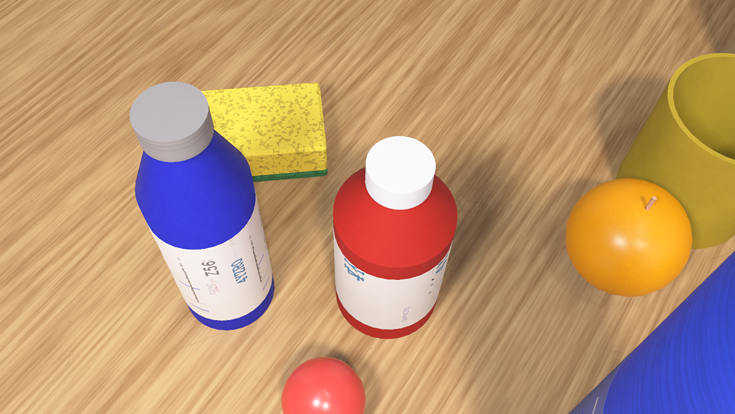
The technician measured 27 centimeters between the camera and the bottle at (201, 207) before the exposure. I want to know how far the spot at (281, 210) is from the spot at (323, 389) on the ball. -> 12.9 centimeters
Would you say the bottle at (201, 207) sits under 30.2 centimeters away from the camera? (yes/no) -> yes
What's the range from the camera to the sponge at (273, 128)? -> 40.1 centimeters
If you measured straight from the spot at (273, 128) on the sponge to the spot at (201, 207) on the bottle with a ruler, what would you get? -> 13.9 centimeters
